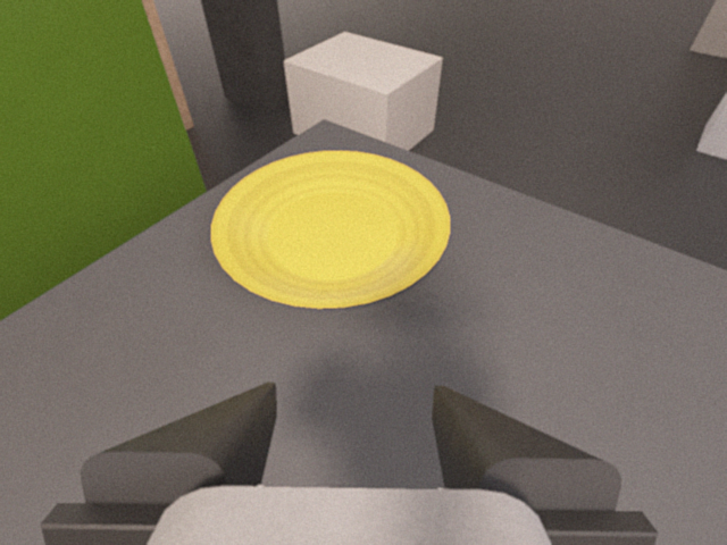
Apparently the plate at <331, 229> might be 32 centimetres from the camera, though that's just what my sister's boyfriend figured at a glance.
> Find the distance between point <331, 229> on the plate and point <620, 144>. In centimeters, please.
187.7 centimetres.
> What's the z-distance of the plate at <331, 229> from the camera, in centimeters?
39.8 centimetres.
